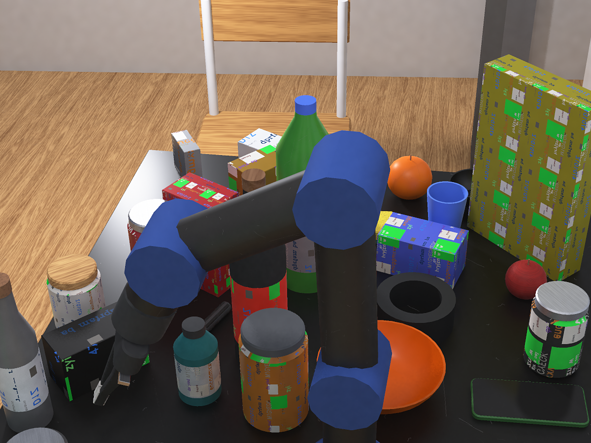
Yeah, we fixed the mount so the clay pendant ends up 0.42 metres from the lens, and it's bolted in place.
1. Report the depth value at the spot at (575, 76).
3.99 metres
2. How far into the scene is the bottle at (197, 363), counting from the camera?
1.23 metres
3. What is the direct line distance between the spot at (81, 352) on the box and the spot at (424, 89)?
2.9 metres
